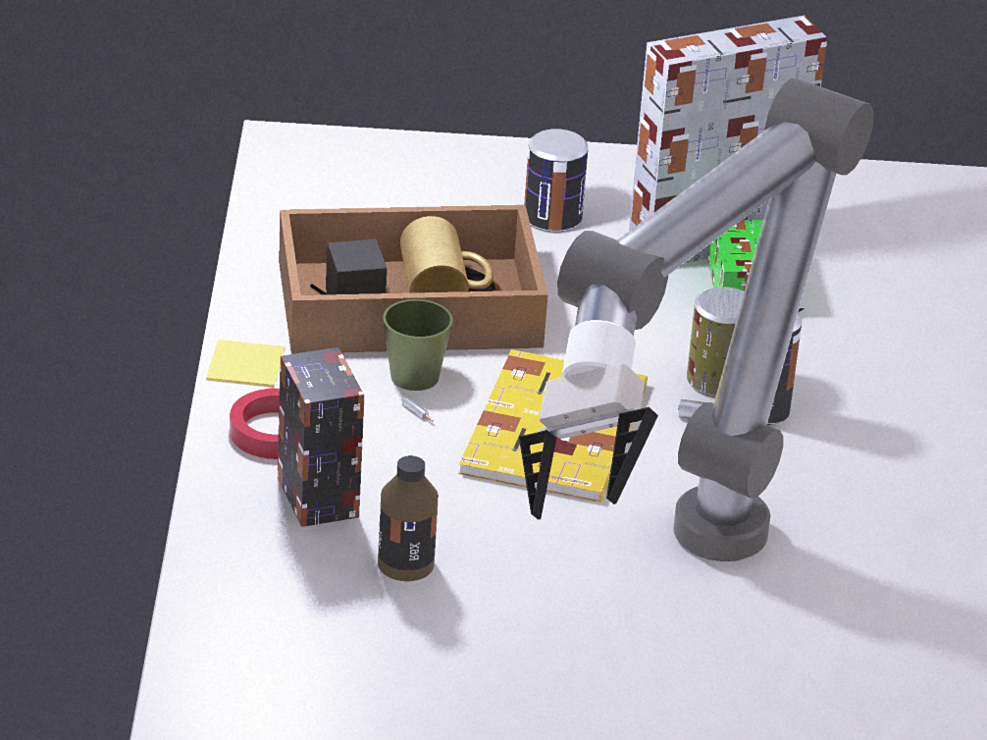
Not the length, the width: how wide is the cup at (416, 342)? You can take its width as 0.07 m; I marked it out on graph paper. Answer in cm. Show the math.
True size = 7.0 cm (as stated)
There's nothing to calculate: the width is 7.0 cm.
